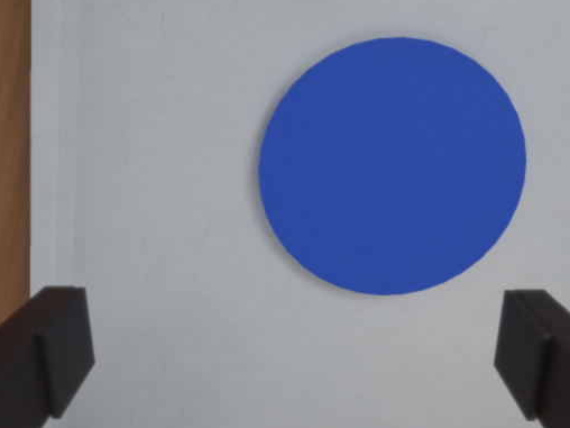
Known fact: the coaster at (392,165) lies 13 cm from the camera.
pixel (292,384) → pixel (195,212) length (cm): 6.2
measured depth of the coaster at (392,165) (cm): 13
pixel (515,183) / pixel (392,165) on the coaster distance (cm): 3.3
